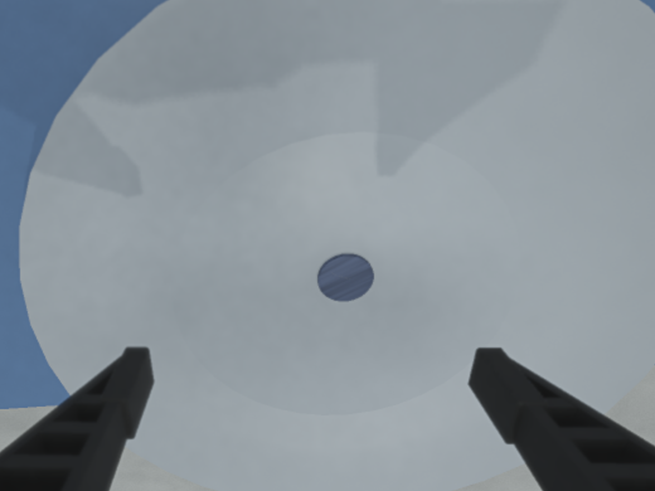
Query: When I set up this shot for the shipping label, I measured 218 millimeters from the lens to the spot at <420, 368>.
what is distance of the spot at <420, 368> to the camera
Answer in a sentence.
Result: That's 218 millimeters.
